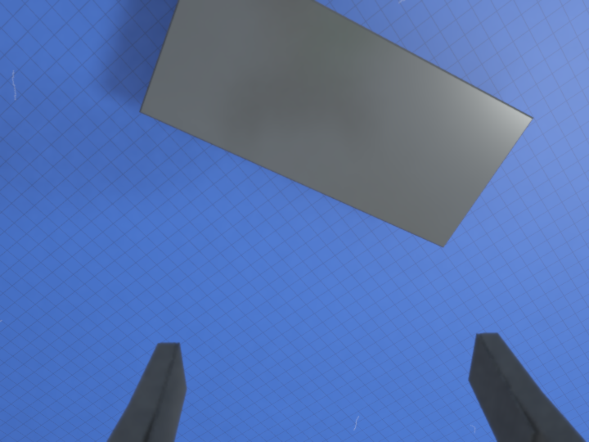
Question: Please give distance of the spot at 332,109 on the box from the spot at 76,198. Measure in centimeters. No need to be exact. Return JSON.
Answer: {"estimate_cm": 16}

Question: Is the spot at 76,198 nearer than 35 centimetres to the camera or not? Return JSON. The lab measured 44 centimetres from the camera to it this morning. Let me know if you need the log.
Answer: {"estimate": false}

